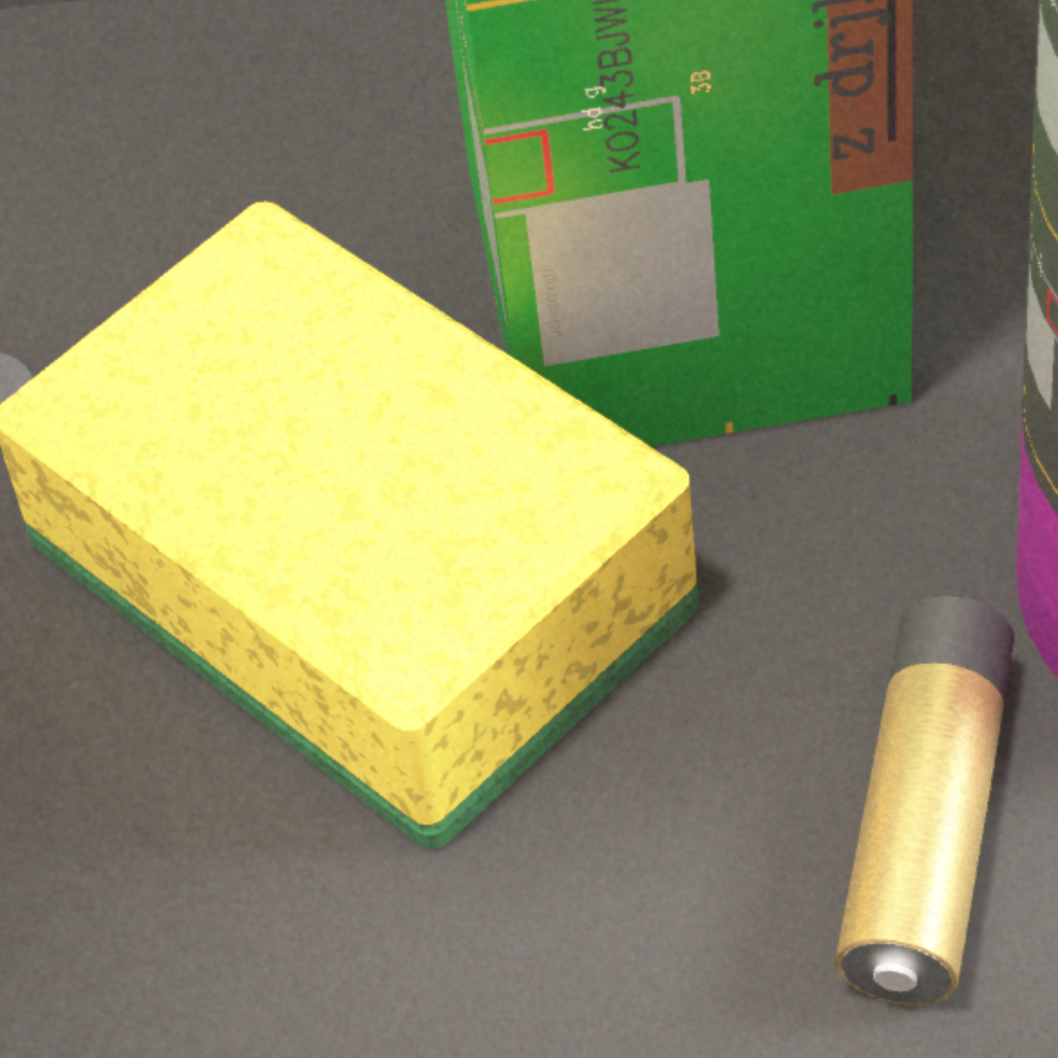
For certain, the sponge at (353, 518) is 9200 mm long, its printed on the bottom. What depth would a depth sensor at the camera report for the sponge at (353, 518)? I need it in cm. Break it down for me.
9200 mm can't be right, so I'll go by the picture.
Physical size ≈ 10.6 cm
Edge pixels: (112, 317), (603, 697)
Size in the image = sqrt((603 - 112)^2 + (697 - 317)^2) = 621 px
Focal length ≈ 3290 px
Distance from the camera = focal length * physical size / size in the image = 3290 * 10.6 / 621 = 56.2 cm
